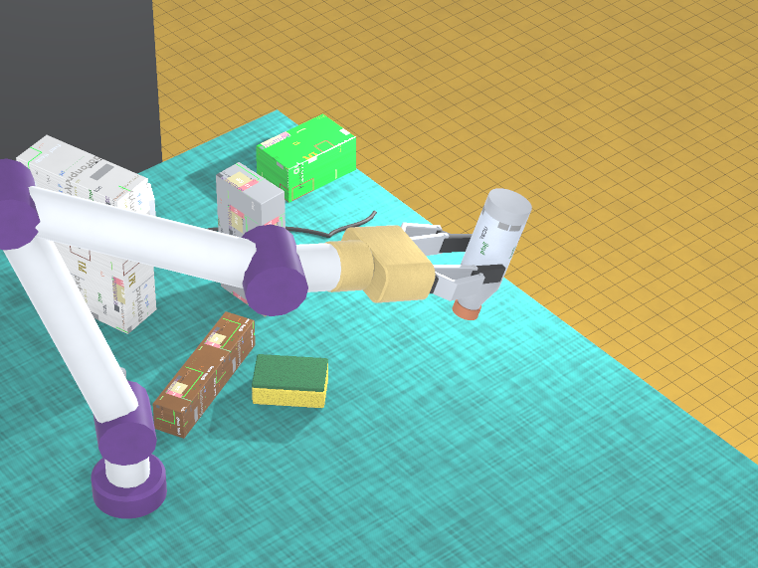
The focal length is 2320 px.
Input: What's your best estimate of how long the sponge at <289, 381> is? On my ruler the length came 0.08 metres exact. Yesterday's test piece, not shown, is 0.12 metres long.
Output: 0.08 metres
